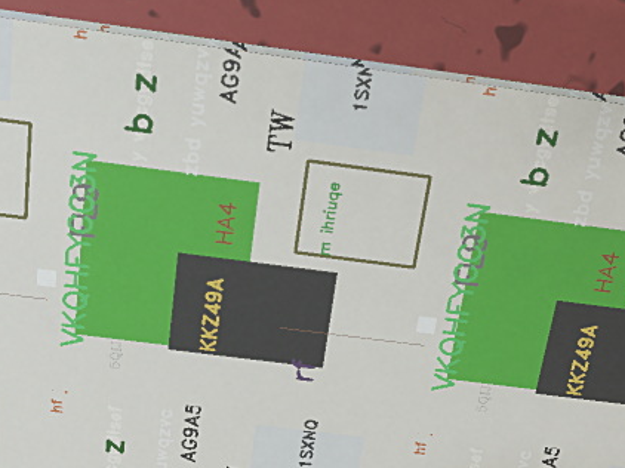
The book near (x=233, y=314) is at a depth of 17cm.
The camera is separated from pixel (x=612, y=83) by 18cm.
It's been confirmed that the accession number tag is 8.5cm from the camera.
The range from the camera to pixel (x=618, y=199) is 16cm.
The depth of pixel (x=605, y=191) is 16cm.
